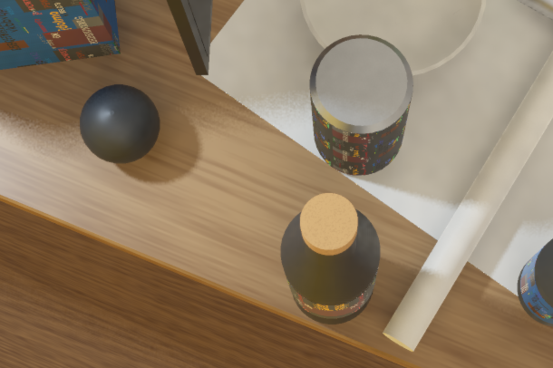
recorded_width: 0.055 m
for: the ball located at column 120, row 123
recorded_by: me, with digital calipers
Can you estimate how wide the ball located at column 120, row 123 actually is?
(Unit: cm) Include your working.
Physical size = 5.5 cm (your figure)
So the width is 5.5 cm.
